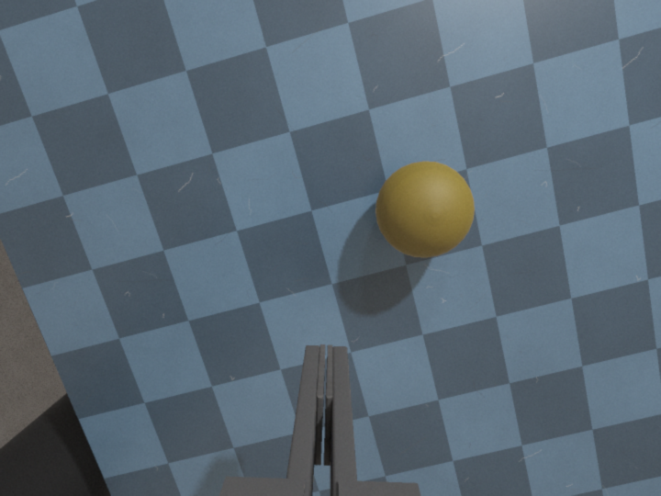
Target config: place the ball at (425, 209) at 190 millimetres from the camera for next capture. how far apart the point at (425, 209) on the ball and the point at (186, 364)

152 millimetres

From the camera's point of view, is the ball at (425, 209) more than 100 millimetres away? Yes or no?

Yes

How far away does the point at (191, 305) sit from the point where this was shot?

212 millimetres

